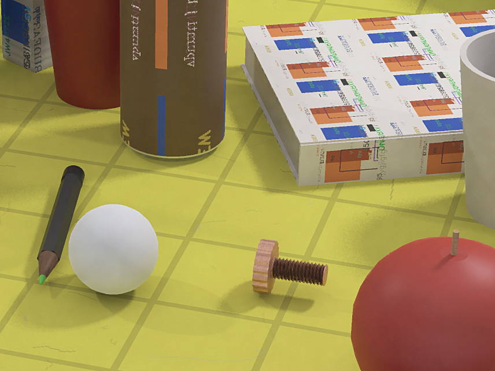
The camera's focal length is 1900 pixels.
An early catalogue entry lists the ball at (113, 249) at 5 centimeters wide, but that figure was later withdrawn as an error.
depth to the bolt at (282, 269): 84 centimeters
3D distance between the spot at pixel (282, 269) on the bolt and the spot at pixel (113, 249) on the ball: 8 centimeters
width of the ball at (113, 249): 4 centimeters
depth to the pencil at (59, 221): 88 centimeters
